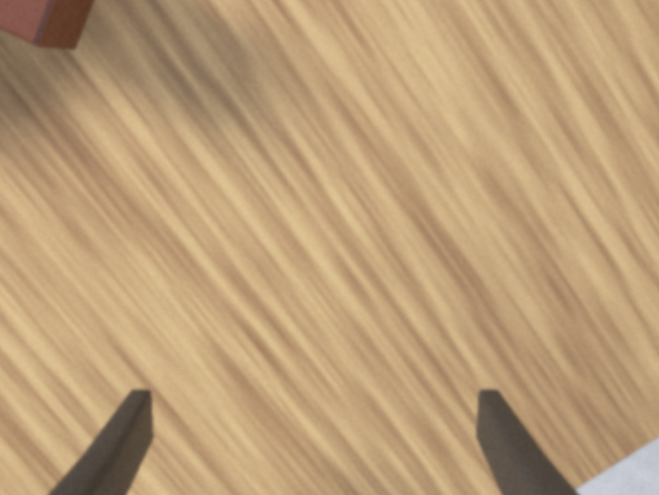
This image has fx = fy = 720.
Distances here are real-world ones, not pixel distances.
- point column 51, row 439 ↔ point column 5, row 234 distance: 5.8 cm
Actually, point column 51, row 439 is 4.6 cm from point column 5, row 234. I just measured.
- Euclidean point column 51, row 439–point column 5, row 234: 4.6 cm
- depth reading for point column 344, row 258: 14.9 cm
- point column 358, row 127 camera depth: 14.3 cm
